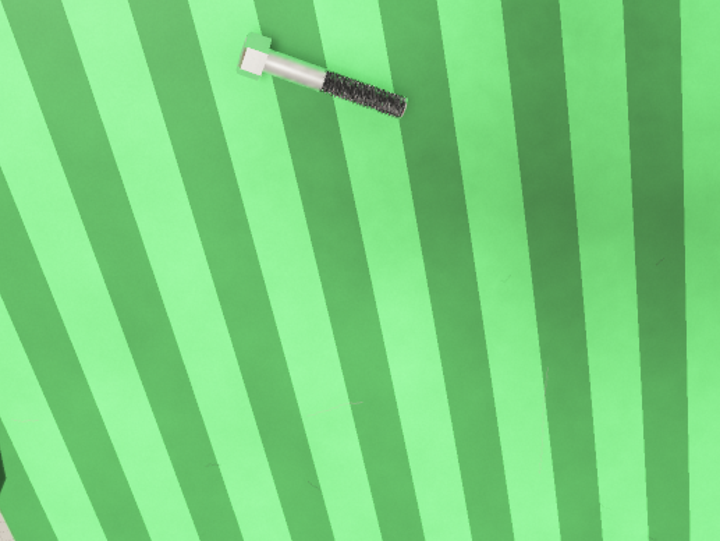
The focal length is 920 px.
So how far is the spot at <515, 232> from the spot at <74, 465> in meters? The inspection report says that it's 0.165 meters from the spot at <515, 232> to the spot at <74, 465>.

0.165

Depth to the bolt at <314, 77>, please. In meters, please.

0.243

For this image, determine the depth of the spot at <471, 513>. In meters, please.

0.331

